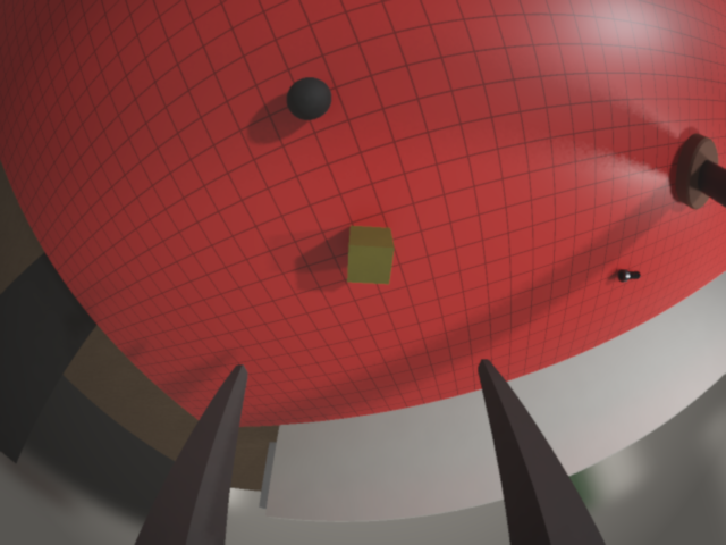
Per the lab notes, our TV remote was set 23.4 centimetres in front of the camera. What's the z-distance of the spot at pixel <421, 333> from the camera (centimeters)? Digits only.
28.6
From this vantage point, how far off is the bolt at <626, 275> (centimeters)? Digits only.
23
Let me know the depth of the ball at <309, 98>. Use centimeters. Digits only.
14.2
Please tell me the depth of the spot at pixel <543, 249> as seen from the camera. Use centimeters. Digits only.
22.9
